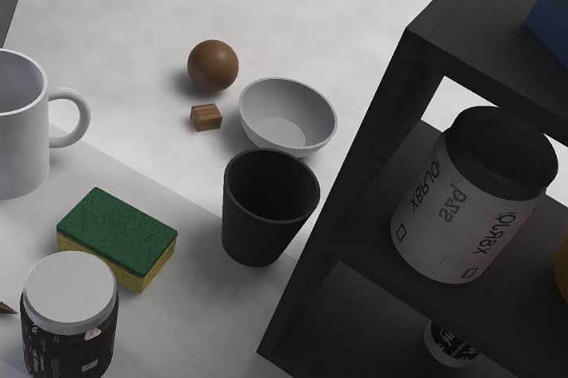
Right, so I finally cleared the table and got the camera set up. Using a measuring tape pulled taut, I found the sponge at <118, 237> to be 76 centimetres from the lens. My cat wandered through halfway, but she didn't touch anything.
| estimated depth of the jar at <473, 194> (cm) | 50.3 |
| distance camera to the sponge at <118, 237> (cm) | 76 |
